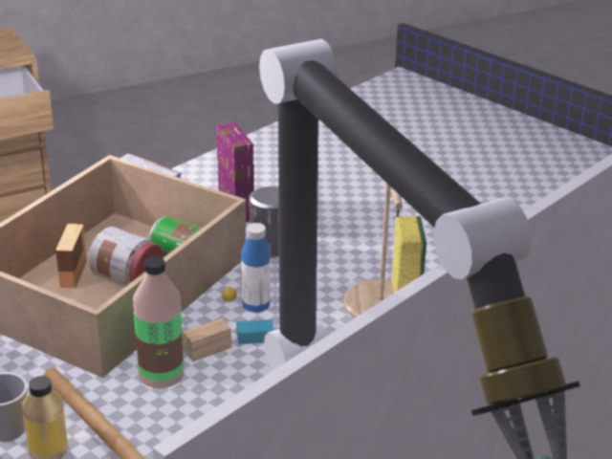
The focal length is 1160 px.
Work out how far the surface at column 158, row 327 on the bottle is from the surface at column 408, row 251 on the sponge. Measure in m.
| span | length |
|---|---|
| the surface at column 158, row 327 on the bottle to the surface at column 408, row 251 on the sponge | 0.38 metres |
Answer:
From the surface at column 158, row 327 on the bottle to the surface at column 408, row 251 on the sponge it is 0.38 metres.
